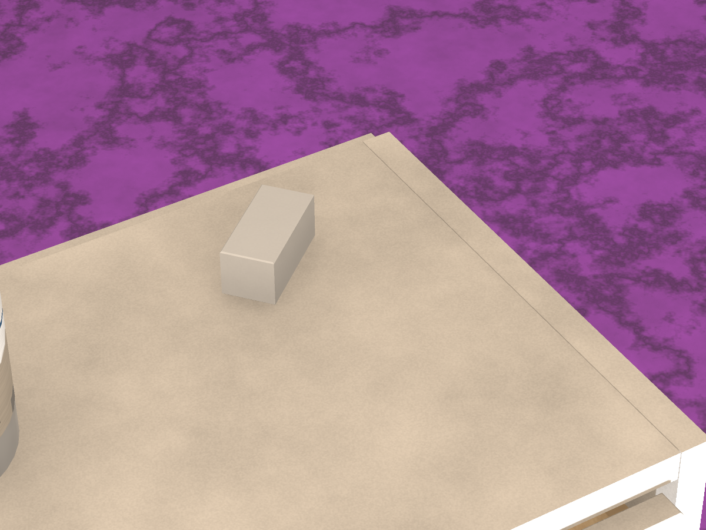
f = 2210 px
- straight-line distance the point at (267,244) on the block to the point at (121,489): 11 cm
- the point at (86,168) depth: 288.2 cm
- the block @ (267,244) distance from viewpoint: 75.9 cm
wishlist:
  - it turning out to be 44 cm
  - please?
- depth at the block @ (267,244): 75.9 cm
